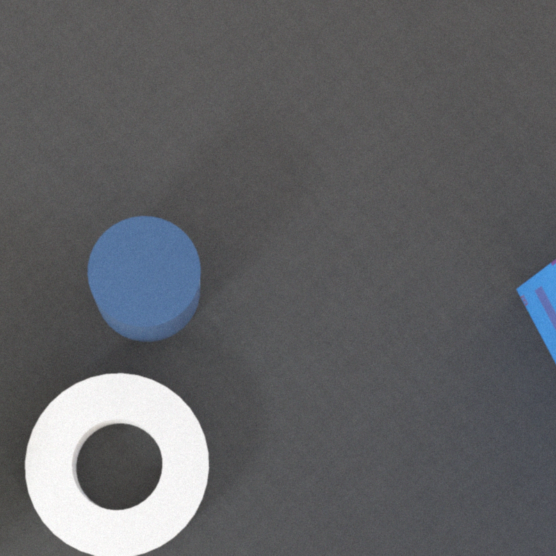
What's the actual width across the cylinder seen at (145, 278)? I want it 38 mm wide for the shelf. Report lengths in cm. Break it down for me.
Depth ≈ 48.7 cm
Endpoints: (88, 279), (199, 279)
Apparent size = 199 - 88 = 111 px
Focal length ≈ 1400 px
True size = depth · apparent size / focal length = 48.7 · 111 / 1400 = 3.9 cm
